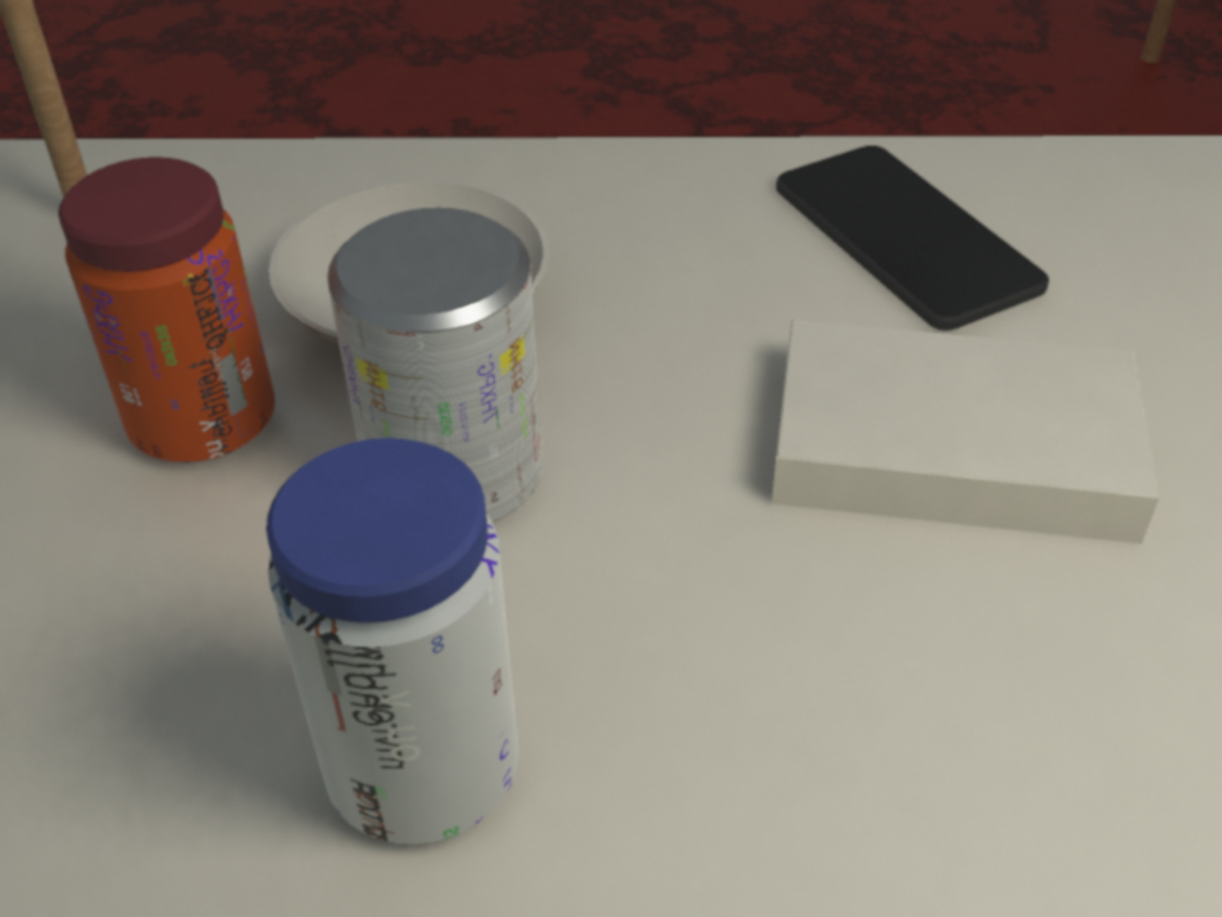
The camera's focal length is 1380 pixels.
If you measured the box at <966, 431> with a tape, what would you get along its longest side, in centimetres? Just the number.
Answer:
14.5
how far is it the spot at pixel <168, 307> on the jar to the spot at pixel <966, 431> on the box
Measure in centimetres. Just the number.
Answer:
31.5
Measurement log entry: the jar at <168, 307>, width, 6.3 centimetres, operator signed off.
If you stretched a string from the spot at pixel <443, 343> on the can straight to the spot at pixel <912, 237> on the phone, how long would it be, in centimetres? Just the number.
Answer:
29.8
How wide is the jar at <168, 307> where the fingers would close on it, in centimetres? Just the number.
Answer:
6.3
